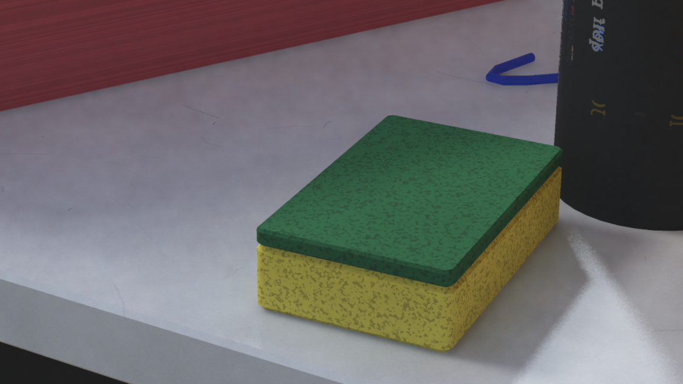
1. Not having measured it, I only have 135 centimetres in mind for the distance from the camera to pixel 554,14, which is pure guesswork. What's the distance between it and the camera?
Close to 85 centimetres.
